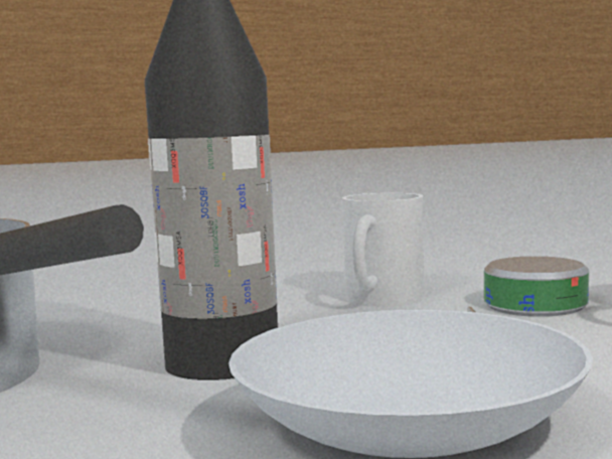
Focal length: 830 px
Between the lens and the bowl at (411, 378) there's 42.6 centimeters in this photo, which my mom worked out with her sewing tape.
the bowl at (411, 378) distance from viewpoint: 42.6 centimeters
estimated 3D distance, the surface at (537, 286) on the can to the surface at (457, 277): 15.5 centimeters
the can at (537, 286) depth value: 55.9 centimeters
